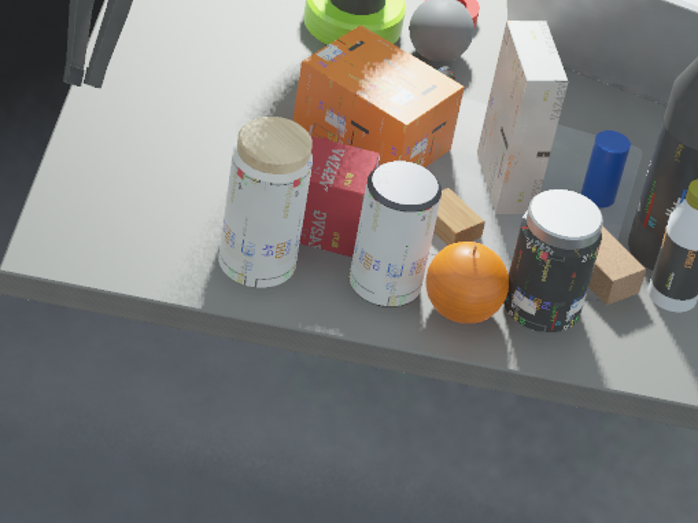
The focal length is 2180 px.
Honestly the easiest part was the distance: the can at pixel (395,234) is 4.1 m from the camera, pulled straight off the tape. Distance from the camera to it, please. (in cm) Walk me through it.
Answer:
Distance from the camera ≈ 410.0 cm (as stated)
No estimate is needed, so the answer is 410.0 cm.
